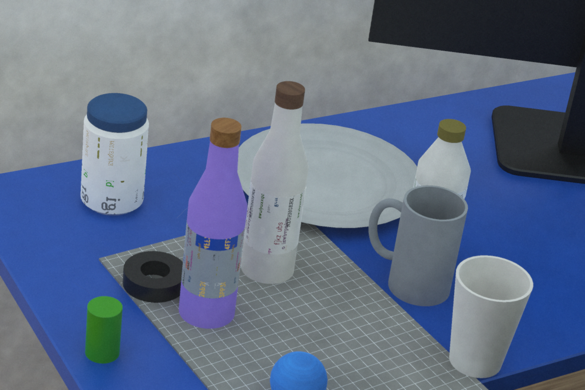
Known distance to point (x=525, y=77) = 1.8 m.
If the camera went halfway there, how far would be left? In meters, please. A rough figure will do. 0.9 m.
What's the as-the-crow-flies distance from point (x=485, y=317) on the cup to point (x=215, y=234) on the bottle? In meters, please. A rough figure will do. About 0.2 m.
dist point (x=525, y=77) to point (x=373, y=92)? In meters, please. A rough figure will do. About 0.2 m.
